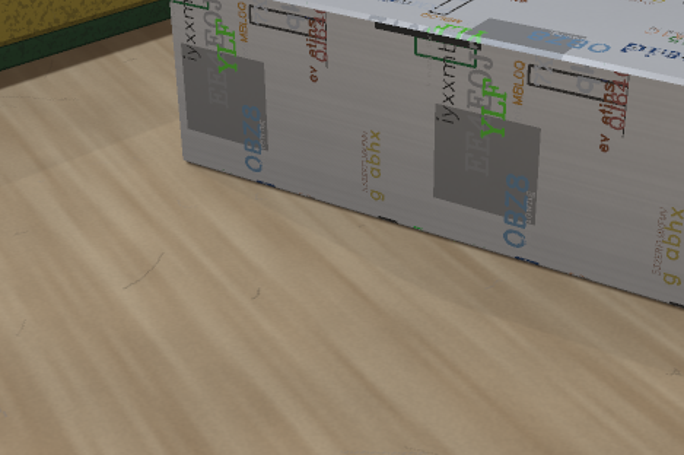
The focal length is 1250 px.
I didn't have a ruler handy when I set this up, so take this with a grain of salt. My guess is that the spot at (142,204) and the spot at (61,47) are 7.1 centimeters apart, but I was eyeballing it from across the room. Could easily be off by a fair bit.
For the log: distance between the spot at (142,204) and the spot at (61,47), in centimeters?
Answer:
Approximately 9.4 centimeters
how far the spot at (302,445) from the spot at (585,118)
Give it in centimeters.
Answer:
Approximately 7.4 centimeters
